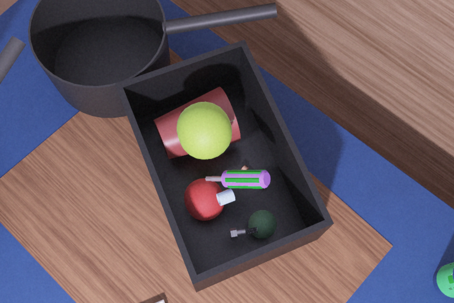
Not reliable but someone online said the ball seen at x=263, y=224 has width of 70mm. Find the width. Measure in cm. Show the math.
Distance from the camera ≈ 77.1 cm
Endpoints: (248, 224), (276, 224)
Span in pixels = 276 - 248 = 28 px
Focal length ≈ 520 px
Actual span = distance from the camera × span in pixels / focal length = 77.1 × 28 / 520 = 4.2 cm
